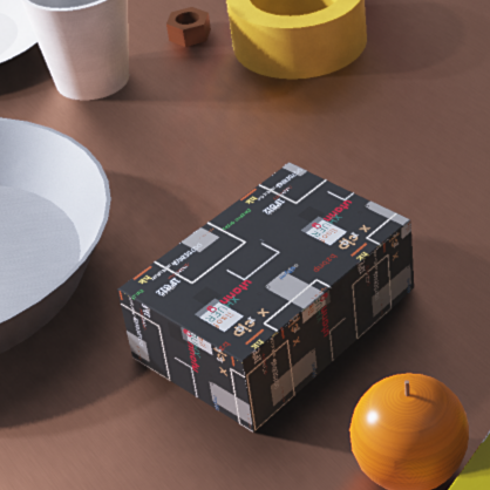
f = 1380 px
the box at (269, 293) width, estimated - 11.8 cm.
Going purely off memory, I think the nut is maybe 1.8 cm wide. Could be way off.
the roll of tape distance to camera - 108.6 cm.
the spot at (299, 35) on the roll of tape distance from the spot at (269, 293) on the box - 31.7 cm.
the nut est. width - 3.5 cm.
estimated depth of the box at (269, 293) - 82.1 cm.
